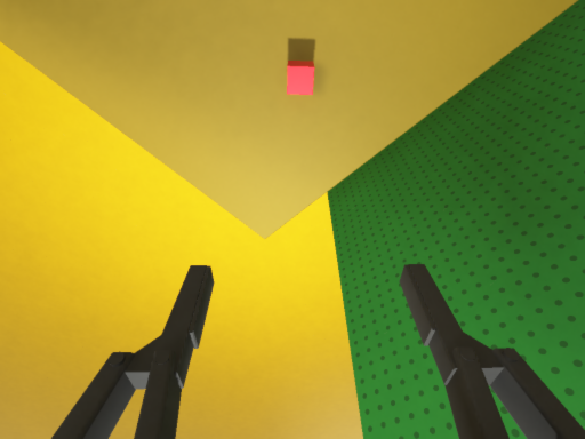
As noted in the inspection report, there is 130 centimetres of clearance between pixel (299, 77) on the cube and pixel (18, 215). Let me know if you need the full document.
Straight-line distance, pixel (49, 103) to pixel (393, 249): 99.7 centimetres.
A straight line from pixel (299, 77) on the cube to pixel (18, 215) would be 130 centimetres long.
